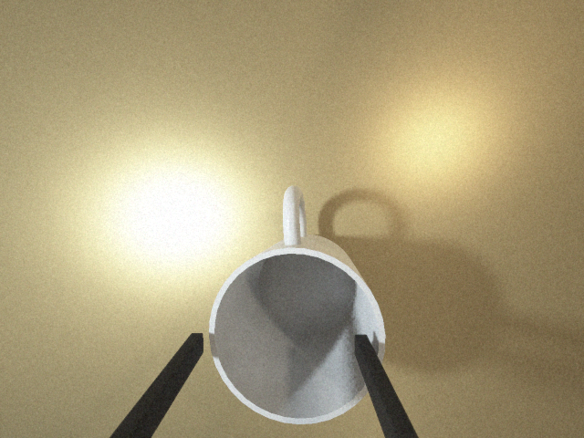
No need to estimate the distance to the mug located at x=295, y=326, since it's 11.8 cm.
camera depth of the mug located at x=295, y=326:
11.8 cm.
